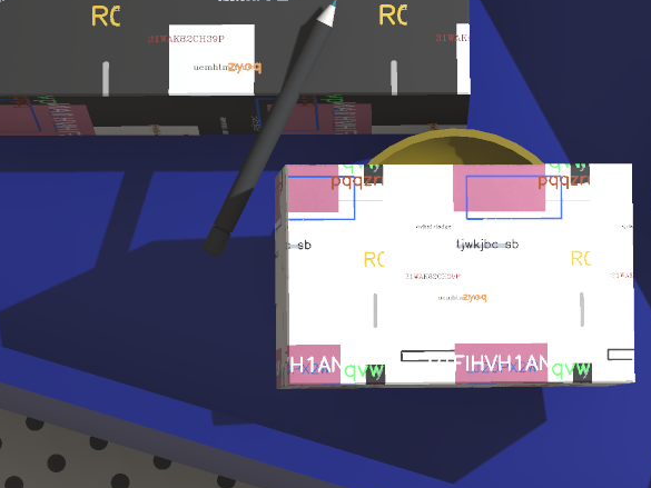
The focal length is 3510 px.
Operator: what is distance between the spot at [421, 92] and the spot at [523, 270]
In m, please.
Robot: About 0.09 m
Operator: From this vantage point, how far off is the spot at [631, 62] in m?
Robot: About 1.38 m
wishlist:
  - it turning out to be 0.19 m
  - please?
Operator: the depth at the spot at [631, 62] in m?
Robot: About 1.38 m
